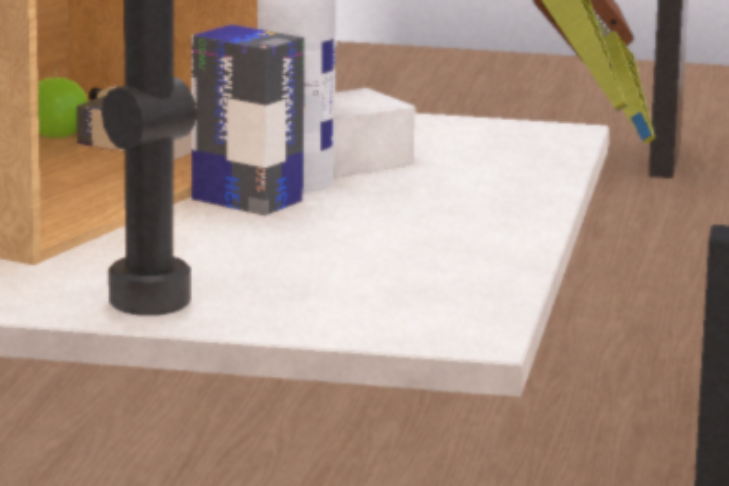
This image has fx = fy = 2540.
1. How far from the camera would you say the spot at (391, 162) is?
Depth: 258 centimetres.
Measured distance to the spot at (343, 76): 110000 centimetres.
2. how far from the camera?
I think there's been a mix-up: it looks like 682 centimetres, not 110000 centimetres.
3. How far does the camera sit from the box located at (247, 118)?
Somewhere near 240 centimetres.
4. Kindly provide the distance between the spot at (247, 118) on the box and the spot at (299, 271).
21 centimetres or so.
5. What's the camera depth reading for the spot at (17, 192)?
I'd estimate 225 centimetres.
